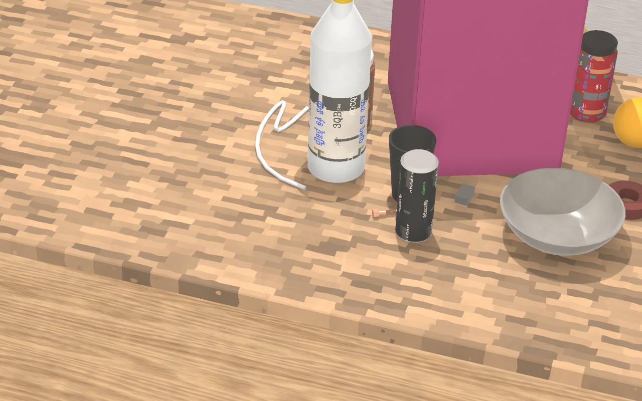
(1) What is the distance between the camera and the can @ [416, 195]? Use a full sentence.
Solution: The can @ [416, 195] is at a depth of 1.95 m.
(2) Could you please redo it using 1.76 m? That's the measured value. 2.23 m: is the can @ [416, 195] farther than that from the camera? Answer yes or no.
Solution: No
